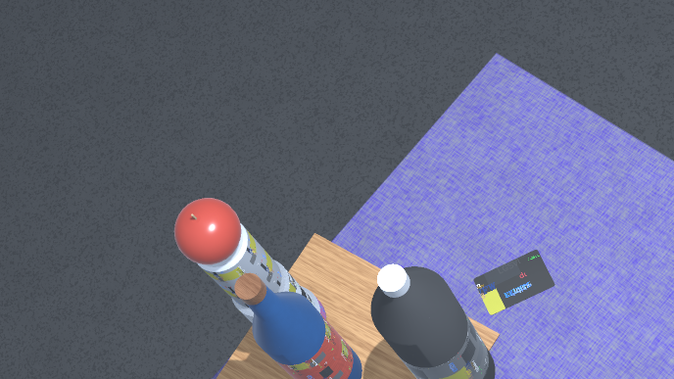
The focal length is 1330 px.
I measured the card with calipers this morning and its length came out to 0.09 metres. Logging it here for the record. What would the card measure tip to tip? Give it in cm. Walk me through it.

True size ≈ 9.0 cm (your figure)
Answer: 9.0 cm
